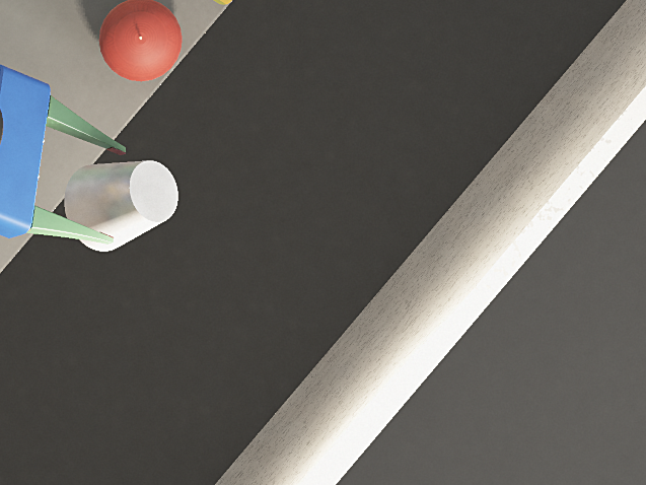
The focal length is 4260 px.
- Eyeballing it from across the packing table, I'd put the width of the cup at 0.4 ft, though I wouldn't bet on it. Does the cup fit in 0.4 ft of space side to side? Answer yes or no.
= Yes
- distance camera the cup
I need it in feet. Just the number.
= 12.5
